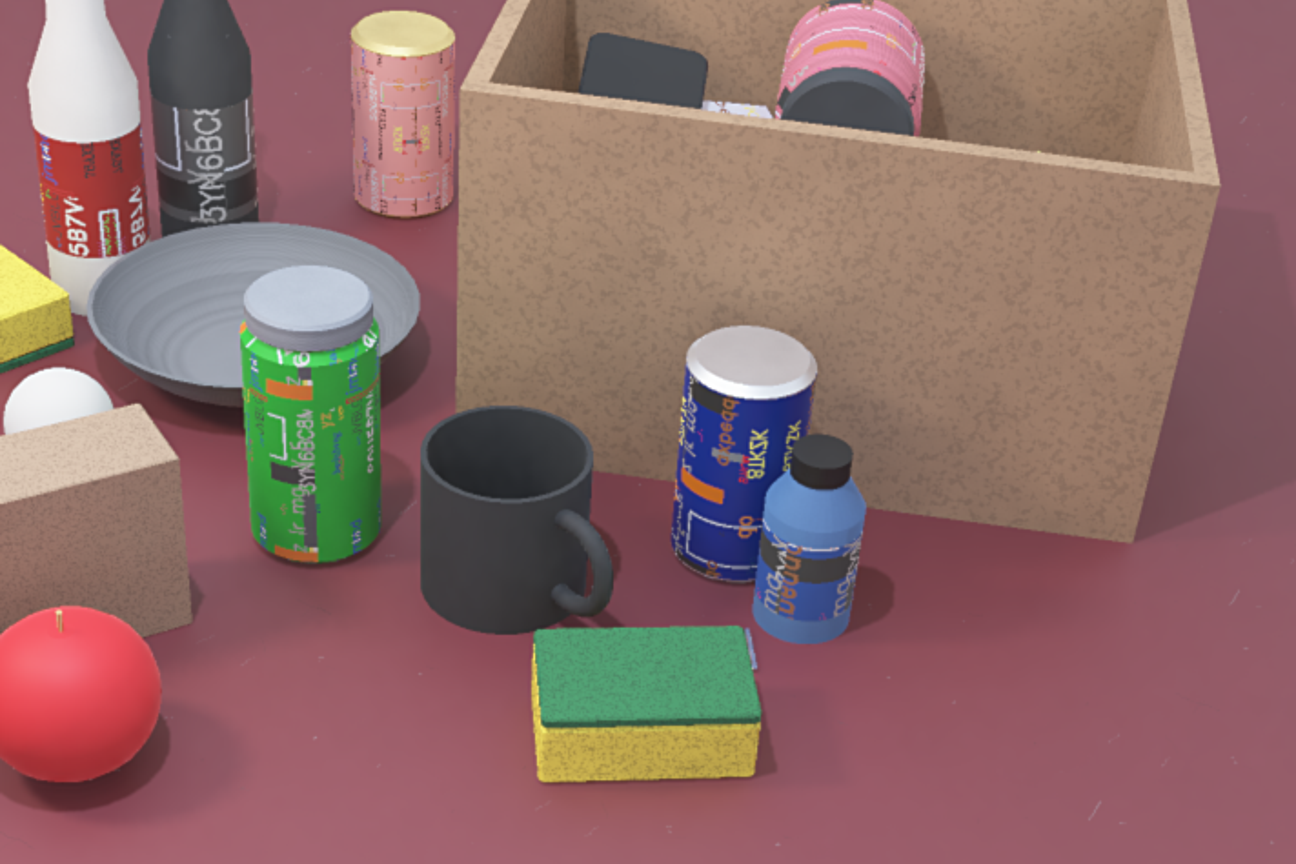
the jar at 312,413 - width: 66 millimetres
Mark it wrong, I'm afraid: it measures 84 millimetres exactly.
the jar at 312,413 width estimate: 84 millimetres
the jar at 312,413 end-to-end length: 194 millimetres
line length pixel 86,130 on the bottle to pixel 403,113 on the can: 283 millimetres
